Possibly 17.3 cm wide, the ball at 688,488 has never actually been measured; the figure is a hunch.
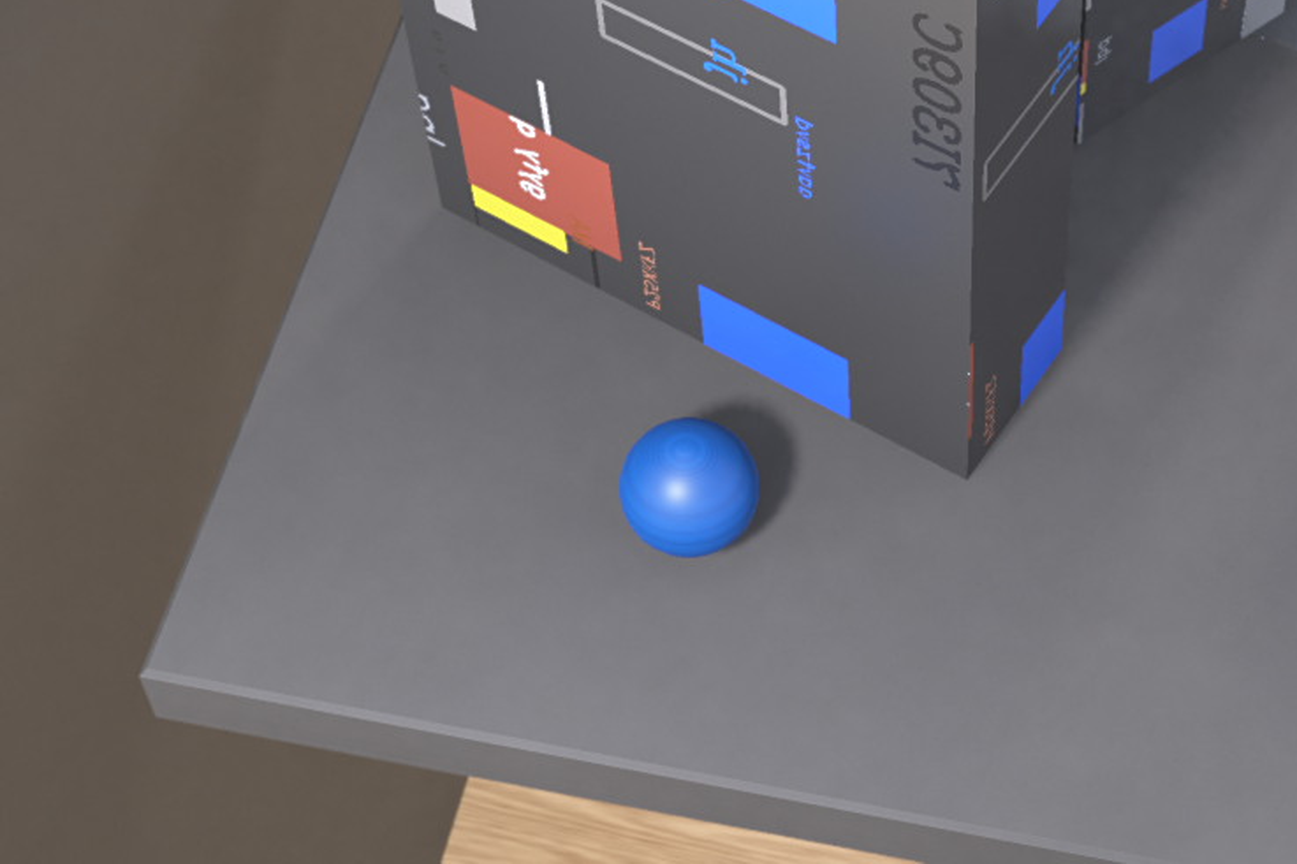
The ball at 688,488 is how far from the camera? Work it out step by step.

Real span ≈ 3.8 cm
Edge pixels: (620, 487), (757, 487)
Apparent span = 757 - 620 = 137 px
Focal length ≈ 3110 px
Depth = focal length · real span / apparent span = 3110 · 3.8 / 137 = 86.3 cm
